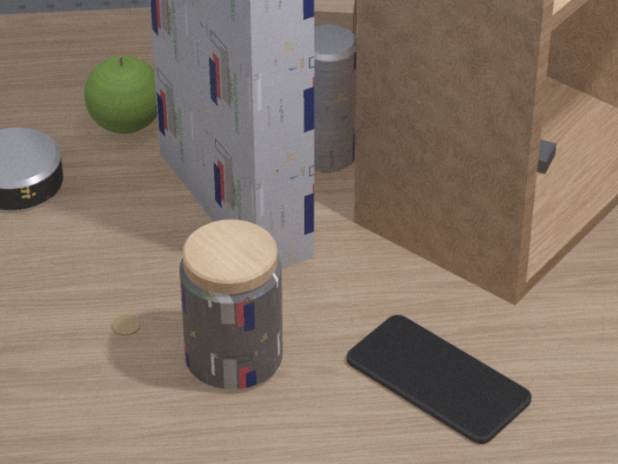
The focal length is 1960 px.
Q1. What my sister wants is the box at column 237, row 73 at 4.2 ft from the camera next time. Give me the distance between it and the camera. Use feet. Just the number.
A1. 5.2

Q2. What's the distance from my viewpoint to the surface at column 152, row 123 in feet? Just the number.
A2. 6.1

